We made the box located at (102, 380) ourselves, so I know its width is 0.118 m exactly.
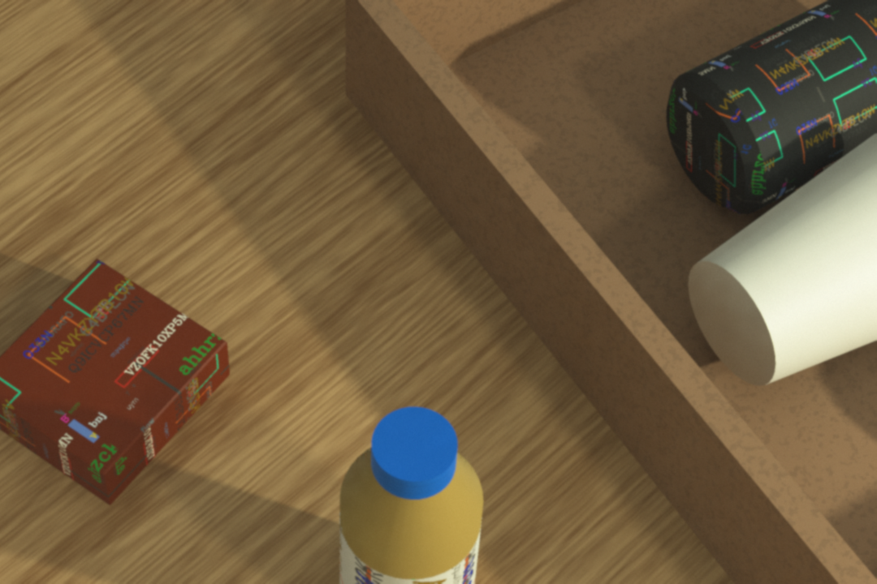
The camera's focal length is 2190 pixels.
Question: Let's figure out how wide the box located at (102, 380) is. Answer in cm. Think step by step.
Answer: True size = 11.8 cm (given)
There's nothing to calculate: the width is 11.8 cm.
